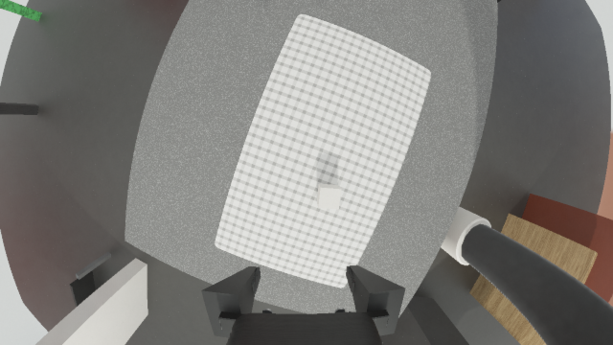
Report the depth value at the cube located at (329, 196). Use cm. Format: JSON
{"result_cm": 28.4}
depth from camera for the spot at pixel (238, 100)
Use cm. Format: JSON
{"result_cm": 29}
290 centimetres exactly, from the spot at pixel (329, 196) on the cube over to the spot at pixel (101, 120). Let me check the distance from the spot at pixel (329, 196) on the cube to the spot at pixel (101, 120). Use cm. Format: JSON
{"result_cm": 290}
